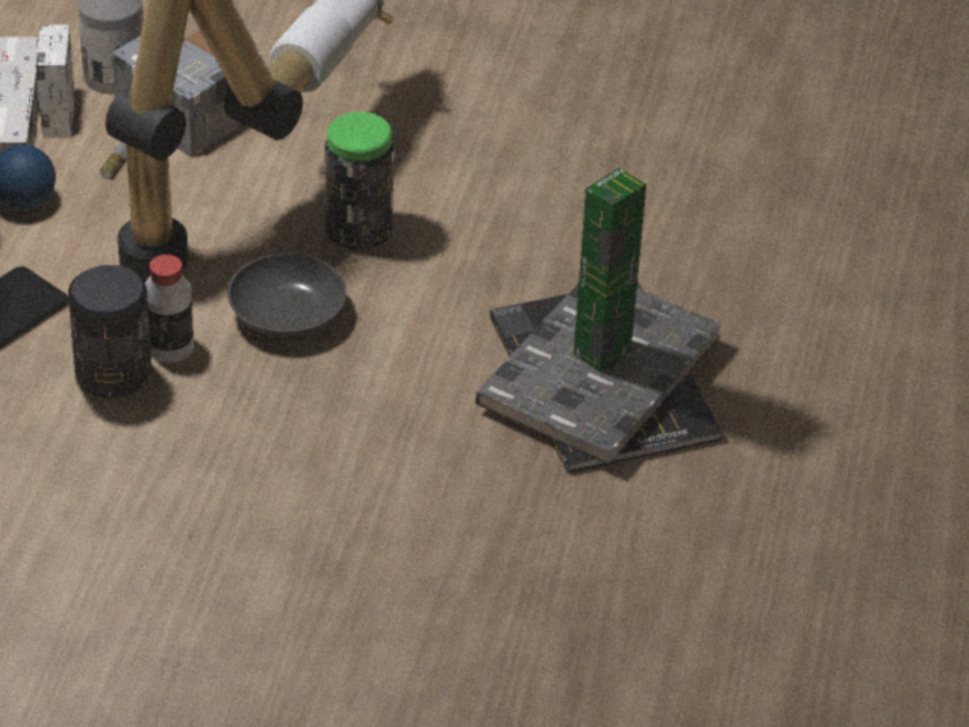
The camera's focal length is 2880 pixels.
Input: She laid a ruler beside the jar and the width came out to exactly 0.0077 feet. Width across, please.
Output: It looks closer to 0.2 feet, so I'd double-check that 0.0077 feet.
